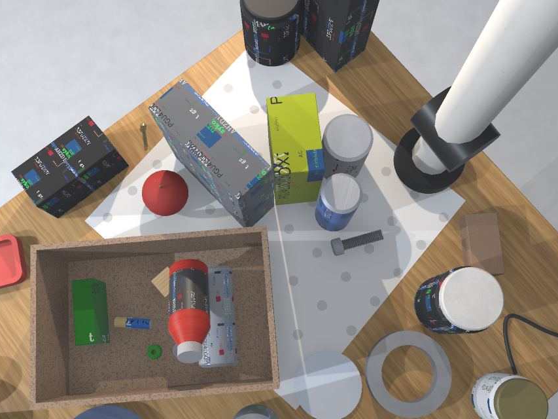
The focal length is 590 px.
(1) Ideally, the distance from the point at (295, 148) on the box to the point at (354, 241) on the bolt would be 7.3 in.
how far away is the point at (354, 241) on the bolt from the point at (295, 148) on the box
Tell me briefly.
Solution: Roughly 7.8 in in a straight line.
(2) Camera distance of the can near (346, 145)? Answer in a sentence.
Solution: It's about 30.6 in away.
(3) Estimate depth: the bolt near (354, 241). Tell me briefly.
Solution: Approximately 33.7 in.
